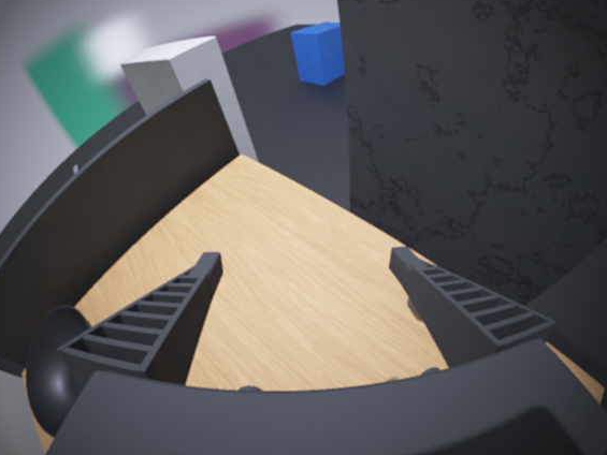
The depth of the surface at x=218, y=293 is 30.4 centimetres.
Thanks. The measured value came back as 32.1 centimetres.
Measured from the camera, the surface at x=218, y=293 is 32.1 centimetres away.
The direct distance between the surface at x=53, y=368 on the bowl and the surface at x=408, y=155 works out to 91.3 centimetres.
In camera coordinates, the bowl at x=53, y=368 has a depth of 23.9 centimetres.
